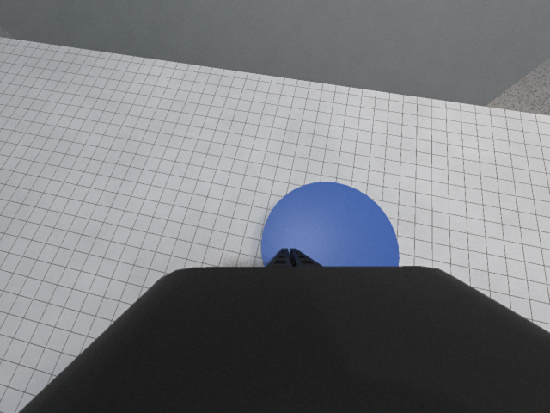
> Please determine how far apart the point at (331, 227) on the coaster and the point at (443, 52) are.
It comes to 582mm.
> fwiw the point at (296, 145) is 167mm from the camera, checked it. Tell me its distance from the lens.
167mm, going by the figure you gave.
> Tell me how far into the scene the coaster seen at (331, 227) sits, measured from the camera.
142mm from the camera.
